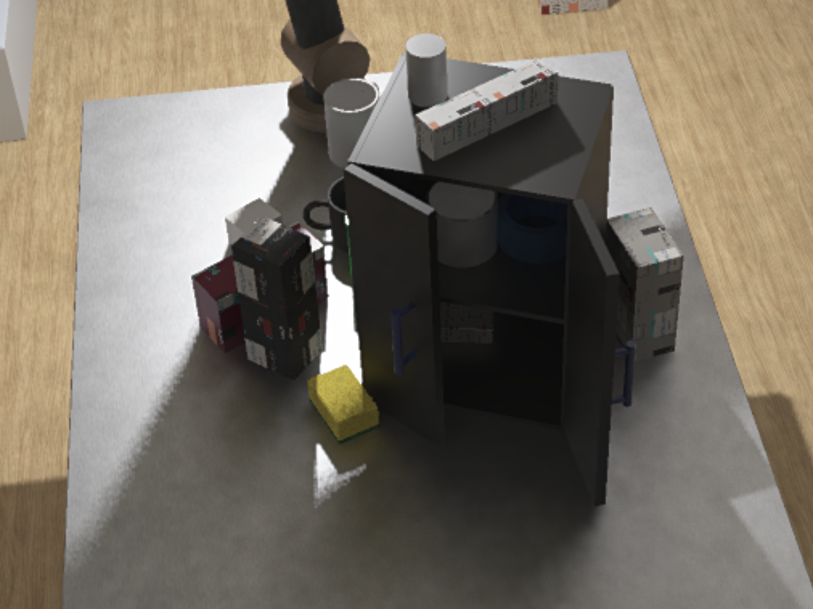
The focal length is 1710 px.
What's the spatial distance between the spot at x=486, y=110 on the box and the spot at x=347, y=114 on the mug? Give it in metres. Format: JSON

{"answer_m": 0.55}

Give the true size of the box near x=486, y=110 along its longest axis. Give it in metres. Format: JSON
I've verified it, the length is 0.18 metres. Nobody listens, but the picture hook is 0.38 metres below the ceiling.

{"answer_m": 0.18}

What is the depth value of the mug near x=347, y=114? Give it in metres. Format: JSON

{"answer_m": 2.41}

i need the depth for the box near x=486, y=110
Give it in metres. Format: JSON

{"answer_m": 1.9}

